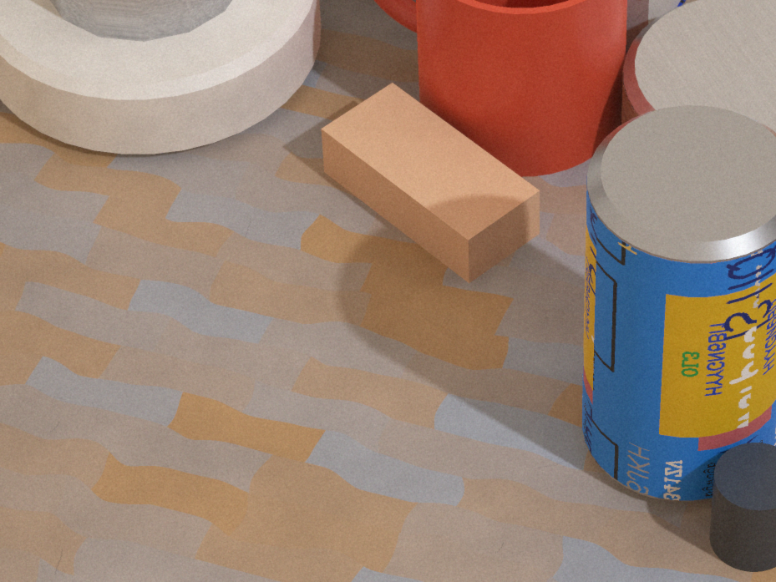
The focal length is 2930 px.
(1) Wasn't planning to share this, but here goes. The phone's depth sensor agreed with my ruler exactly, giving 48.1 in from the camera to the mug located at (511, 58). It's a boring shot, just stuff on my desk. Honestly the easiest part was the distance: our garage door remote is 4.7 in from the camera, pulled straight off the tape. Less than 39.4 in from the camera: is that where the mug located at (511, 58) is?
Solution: No.
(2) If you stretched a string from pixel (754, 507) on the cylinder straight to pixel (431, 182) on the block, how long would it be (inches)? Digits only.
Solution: 8.8
